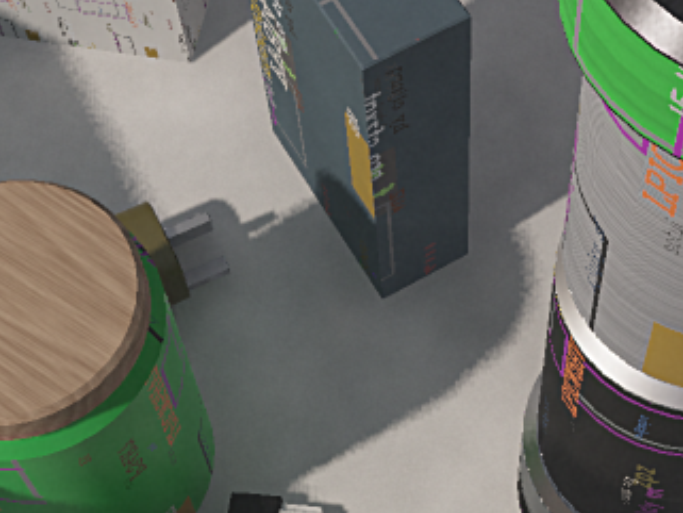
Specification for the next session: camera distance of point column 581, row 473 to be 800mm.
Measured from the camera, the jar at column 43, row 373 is 486mm away.
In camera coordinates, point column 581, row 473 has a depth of 462mm.
